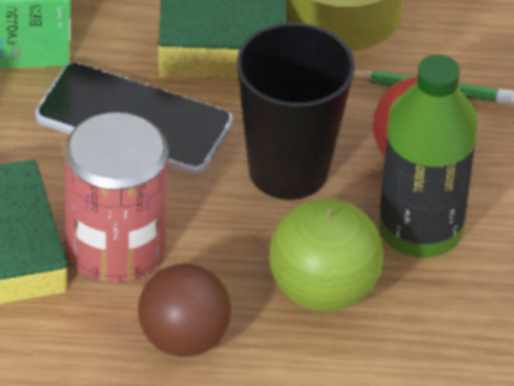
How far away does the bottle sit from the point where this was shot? It's about 2.22 m away.
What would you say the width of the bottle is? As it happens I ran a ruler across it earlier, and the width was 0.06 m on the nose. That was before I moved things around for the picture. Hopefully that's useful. 0.06 m wide.
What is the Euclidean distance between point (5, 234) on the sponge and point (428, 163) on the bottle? I get 0.3 m.
